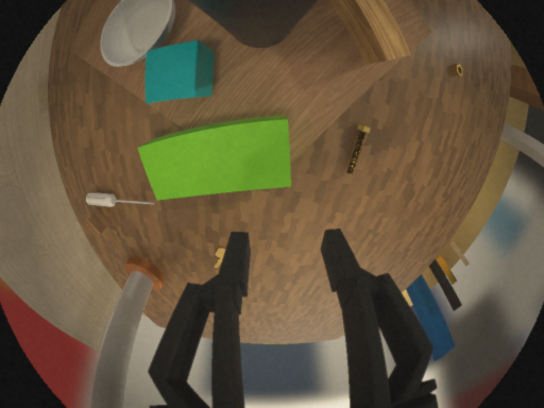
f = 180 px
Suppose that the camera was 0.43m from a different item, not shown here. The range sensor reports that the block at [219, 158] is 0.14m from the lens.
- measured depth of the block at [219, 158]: 0.14m
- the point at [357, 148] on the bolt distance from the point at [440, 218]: 0.26m
